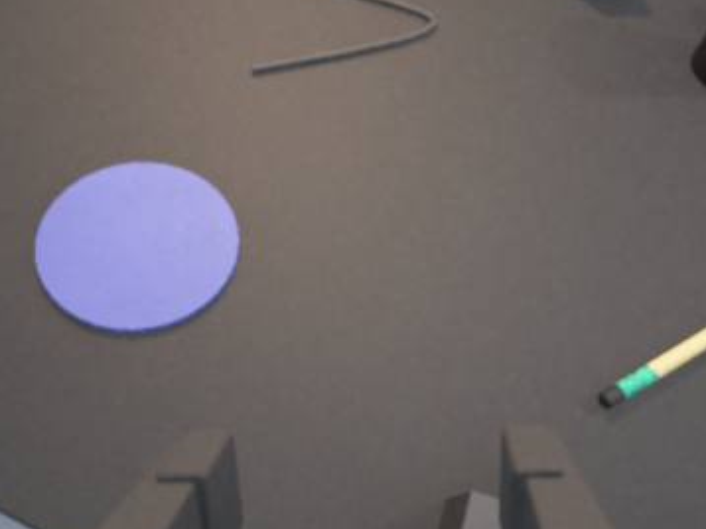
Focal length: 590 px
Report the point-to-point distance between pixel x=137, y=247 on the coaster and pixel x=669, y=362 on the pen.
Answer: 29 centimetres
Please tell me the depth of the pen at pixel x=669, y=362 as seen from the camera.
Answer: 30.7 centimetres
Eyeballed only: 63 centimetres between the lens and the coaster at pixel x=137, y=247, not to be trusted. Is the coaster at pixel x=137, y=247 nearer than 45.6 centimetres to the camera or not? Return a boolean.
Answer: true
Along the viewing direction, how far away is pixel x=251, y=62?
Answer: 37.8 centimetres
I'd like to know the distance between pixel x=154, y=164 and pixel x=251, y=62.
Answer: 9.3 centimetres
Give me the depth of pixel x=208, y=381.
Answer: 29.1 centimetres
